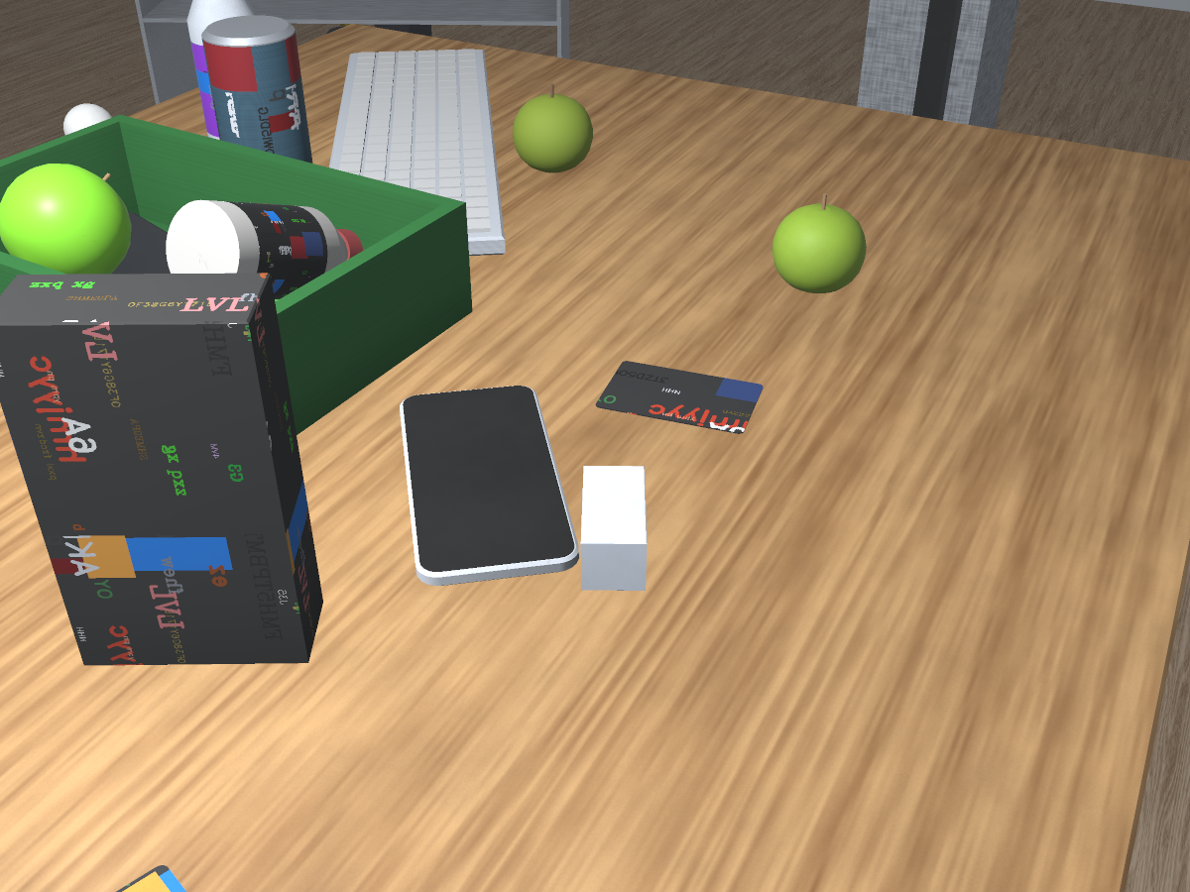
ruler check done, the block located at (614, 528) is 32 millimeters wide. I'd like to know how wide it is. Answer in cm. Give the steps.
Real size = 3.2 cm (as stated)
So the width is 3.2 cm.
